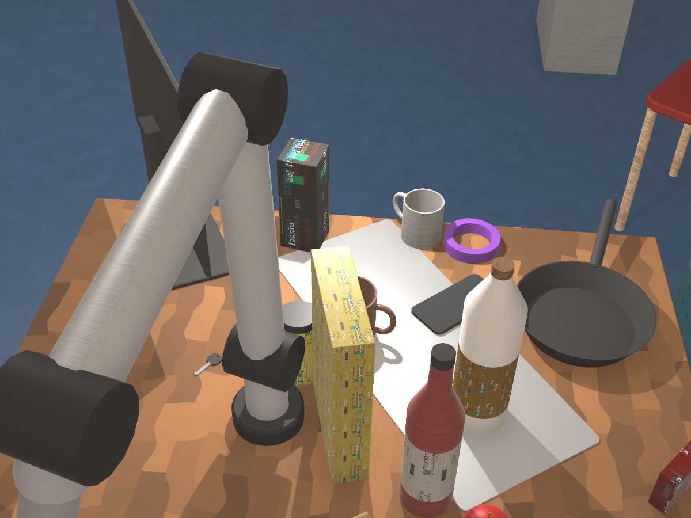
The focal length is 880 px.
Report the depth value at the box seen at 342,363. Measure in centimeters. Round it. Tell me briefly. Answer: Close to 111 centimeters.
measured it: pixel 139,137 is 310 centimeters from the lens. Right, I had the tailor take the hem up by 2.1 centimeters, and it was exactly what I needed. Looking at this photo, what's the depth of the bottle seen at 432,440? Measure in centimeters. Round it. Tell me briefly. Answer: That's 113 centimeters.
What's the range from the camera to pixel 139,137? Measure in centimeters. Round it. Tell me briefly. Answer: 310 centimeters, as you mentioned.
